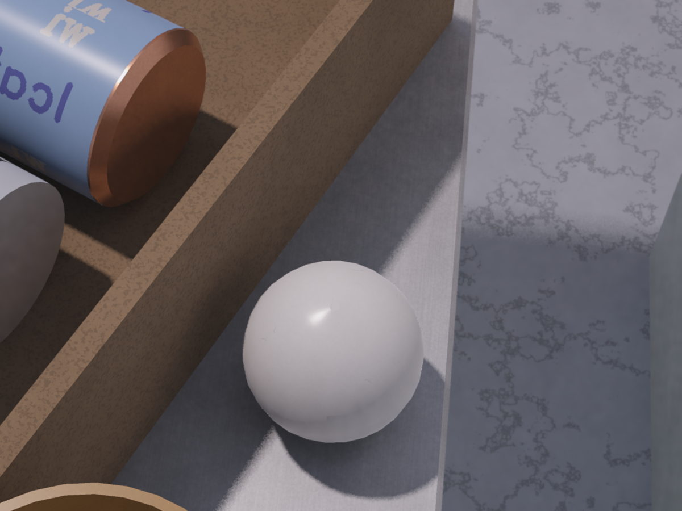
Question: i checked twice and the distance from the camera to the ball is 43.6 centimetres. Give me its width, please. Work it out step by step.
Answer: Depth = 43.6 cm (given)
Edge pixels: (242, 354), (423, 348)
Size in pixels = √((423 - 242)² + (354 - 348)²) = 181 px
Focal length ≈ 1420 px
Physical size = depth · size in pixels / focal length = 43.6 · 181 / 1420 = 5.6 cm
